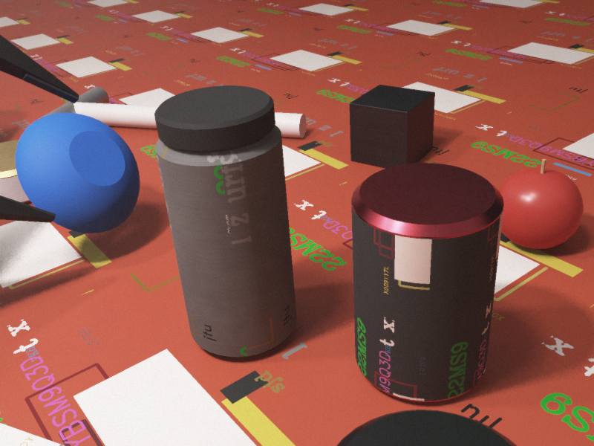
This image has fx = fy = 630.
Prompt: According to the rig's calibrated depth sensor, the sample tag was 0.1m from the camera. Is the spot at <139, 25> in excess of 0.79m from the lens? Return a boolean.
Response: true

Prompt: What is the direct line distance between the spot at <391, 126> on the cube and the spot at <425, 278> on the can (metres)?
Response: 0.295

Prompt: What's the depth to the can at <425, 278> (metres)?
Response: 0.295

